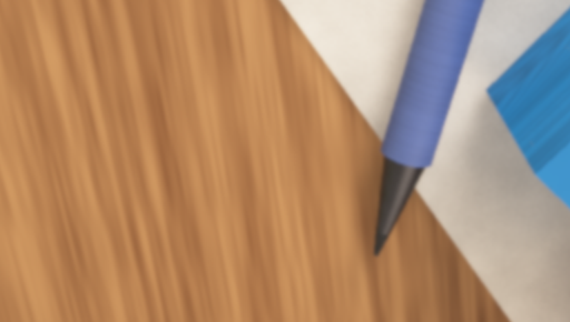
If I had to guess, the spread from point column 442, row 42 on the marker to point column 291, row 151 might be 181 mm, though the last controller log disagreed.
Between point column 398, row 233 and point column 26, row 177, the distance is 126 mm.
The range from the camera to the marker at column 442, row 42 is 215 mm.
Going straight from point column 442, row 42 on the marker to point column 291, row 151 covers 65 mm.
